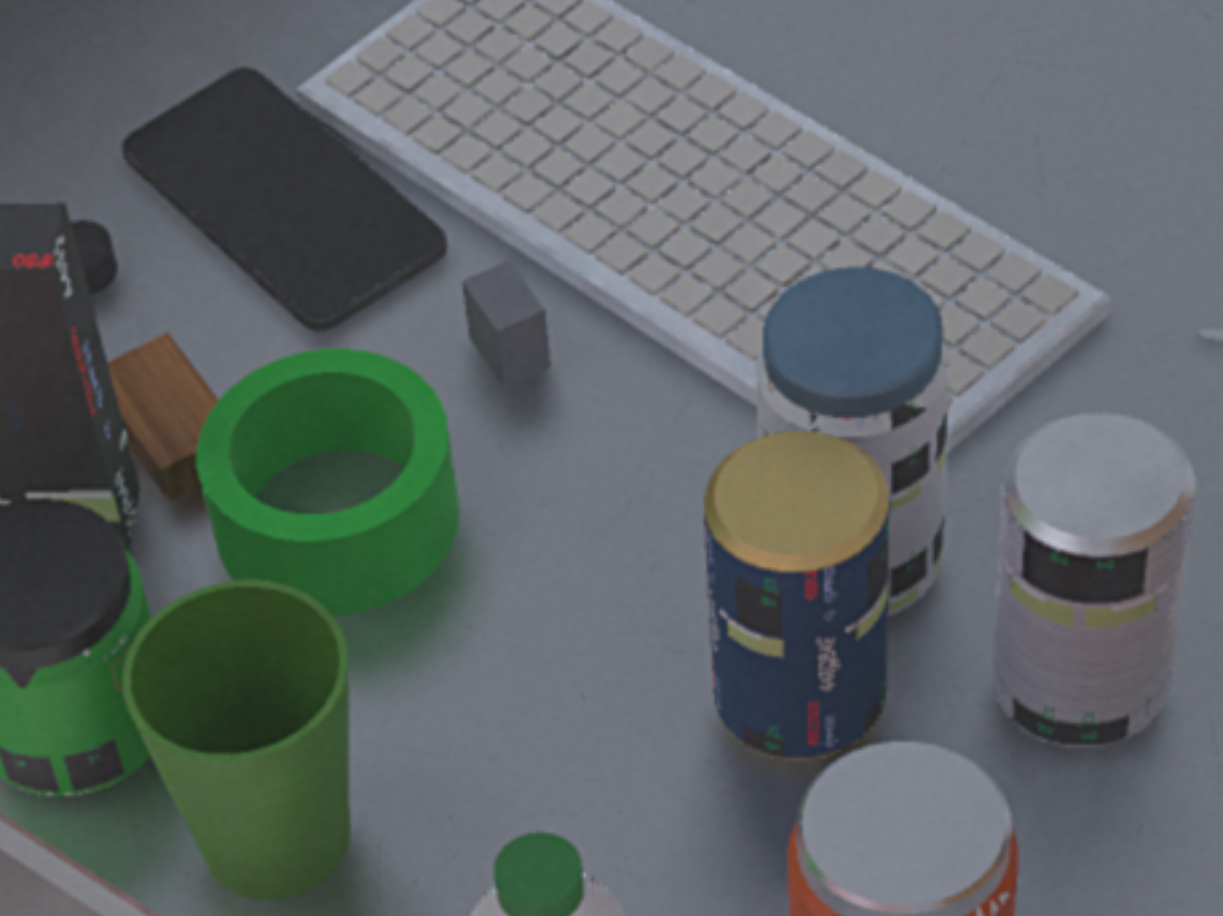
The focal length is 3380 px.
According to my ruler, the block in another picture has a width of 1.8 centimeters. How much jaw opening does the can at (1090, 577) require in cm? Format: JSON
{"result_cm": 6.4}

